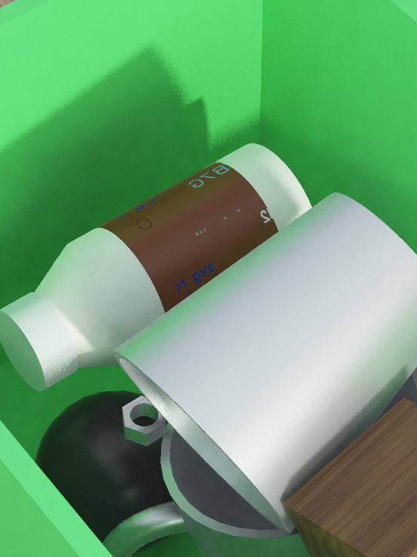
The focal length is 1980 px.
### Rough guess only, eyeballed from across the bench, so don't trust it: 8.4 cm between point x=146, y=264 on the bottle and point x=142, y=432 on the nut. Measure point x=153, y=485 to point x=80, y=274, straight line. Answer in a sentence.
In the real scene, point x=153, y=485 and point x=80, y=274 are separated by 7.5 cm, point to point.

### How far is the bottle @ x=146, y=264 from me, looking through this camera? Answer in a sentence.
The distance from the camera to the bottle @ x=146, y=264 is 64.3 cm.

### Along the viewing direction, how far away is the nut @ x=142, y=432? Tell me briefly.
The camera is separated from the nut @ x=142, y=432 by 61 cm.

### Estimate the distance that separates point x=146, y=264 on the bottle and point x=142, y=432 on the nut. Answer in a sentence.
The segment joining point x=146, y=264 on the bottle and point x=142, y=432 on the nut has a length of 6.2 cm.

